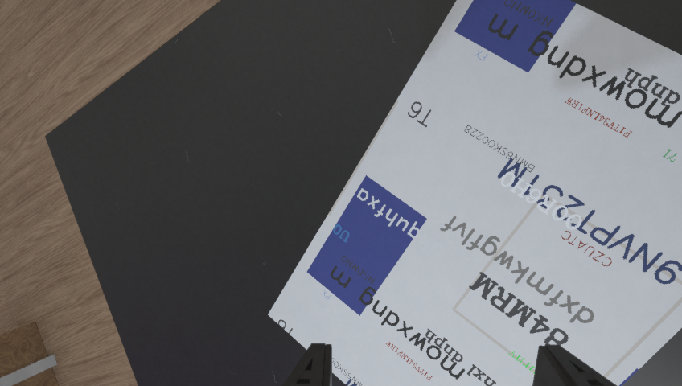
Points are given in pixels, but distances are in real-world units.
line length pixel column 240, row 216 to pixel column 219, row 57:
12.9 cm
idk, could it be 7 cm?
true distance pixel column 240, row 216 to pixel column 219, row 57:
12.9 cm
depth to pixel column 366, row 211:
31.5 cm
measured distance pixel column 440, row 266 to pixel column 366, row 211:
6.3 cm
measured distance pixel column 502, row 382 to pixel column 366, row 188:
15.6 cm
